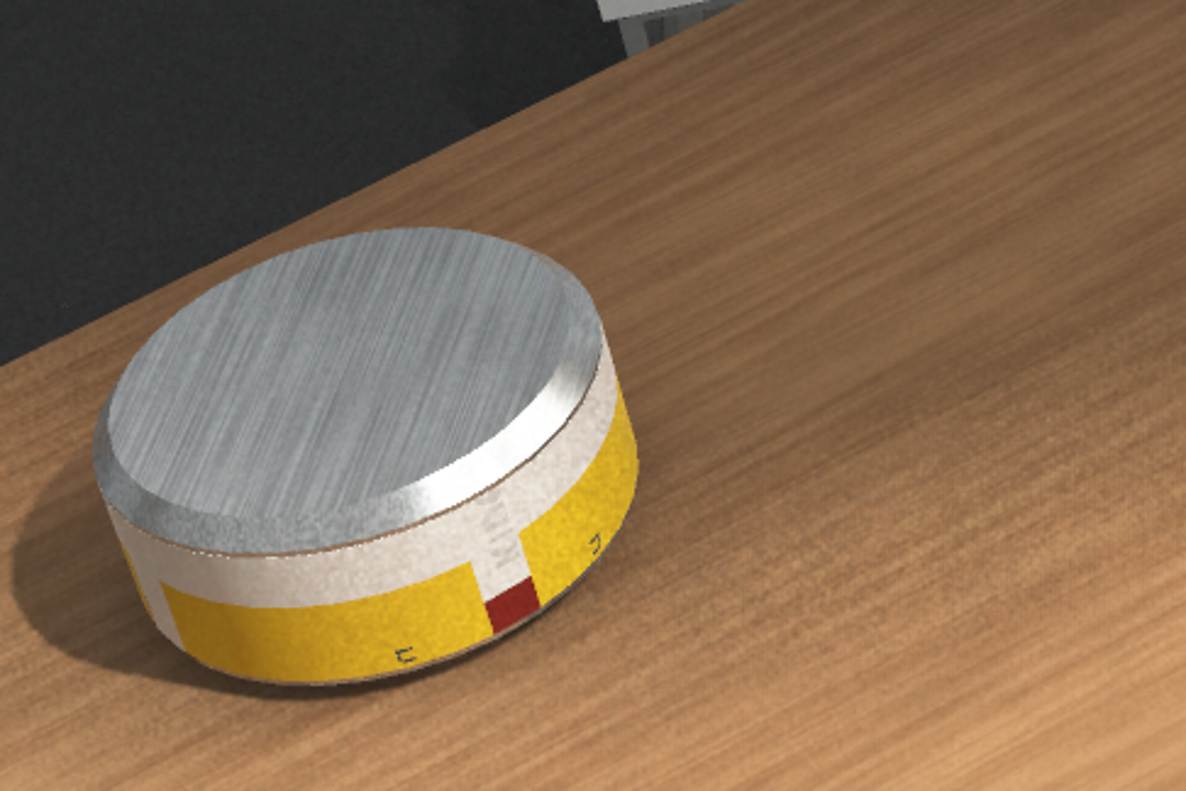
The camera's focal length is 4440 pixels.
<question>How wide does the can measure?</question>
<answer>8.3cm</answer>
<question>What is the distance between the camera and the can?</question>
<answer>69.1cm</answer>
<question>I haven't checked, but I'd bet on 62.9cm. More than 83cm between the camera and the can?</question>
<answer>nope</answer>
